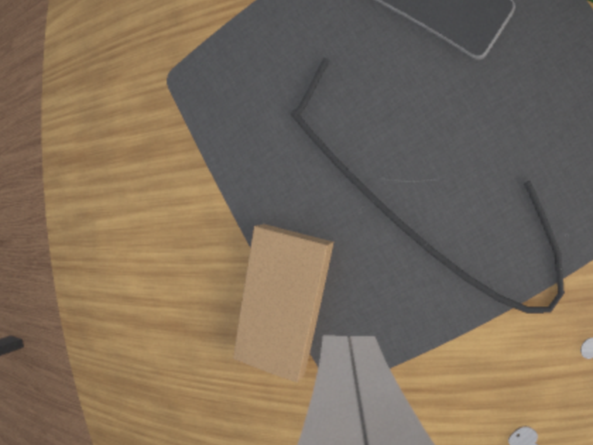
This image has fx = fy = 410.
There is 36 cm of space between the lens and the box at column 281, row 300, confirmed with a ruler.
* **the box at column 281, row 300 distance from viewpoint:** 36 cm
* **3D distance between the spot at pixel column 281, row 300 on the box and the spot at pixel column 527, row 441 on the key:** 28 cm
